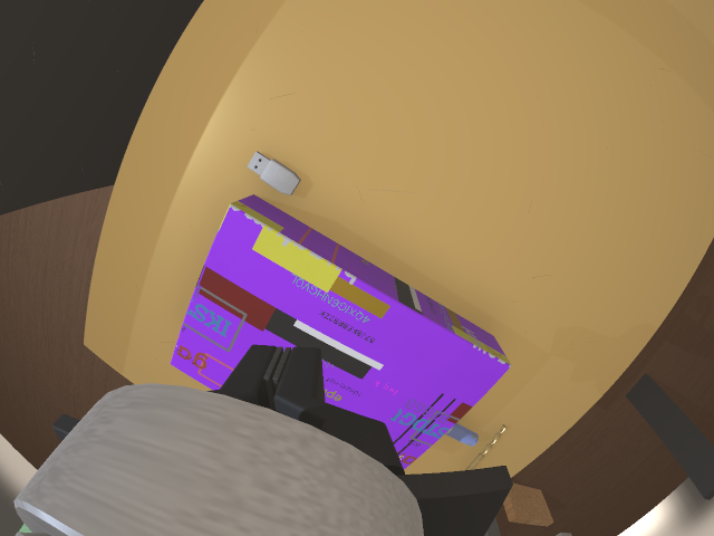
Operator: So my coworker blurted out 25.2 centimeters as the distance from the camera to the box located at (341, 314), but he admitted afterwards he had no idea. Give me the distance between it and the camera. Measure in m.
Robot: Close to 0.193 meters.
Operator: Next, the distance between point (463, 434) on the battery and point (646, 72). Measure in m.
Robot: The distance is about 0.358 meters.
